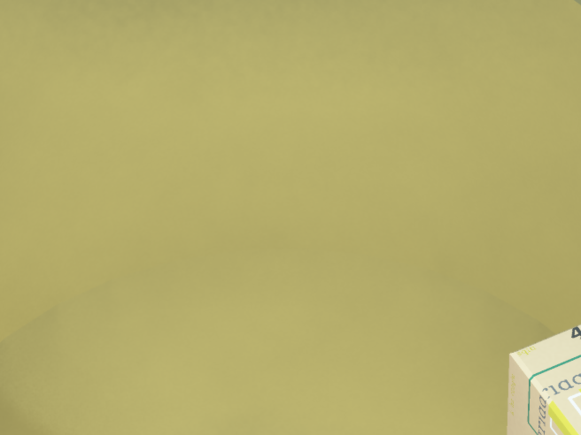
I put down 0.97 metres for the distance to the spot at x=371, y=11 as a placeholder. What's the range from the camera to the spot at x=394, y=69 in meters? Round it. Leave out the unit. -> 0.95
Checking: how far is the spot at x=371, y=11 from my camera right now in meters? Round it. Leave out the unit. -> 0.93
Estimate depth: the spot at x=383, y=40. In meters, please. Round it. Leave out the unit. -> 0.94
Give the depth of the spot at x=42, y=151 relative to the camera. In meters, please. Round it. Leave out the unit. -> 0.95
